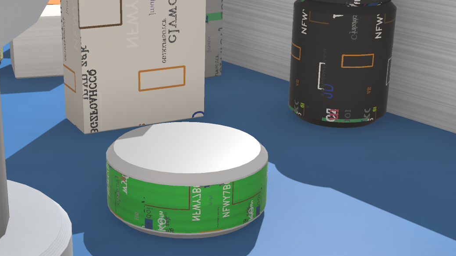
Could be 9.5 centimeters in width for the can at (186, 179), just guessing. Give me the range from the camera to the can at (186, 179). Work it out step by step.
True size ≈ 8.2 cm
Opposite edges: (106, 180), (266, 180)
Size in pixels = 266 - 106 = 160 px
Focal length ≈ 830 px
Distance from the camera = focal length * true size / size in pixels = 830 * 8.2 / 160 = 42.5 cm
